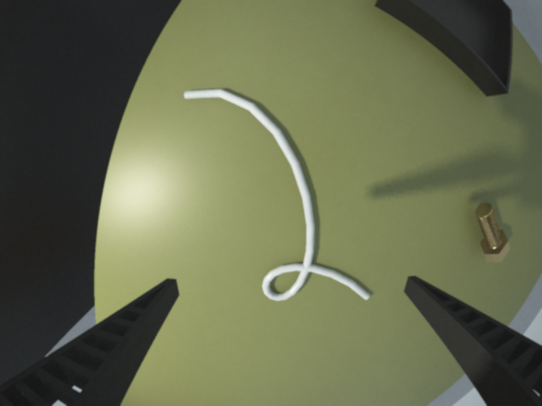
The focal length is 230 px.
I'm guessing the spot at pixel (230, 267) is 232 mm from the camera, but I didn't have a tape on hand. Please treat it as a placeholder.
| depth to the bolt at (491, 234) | 141 mm. |
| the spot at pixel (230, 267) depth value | 180 mm. |
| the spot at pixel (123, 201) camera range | 171 mm. |
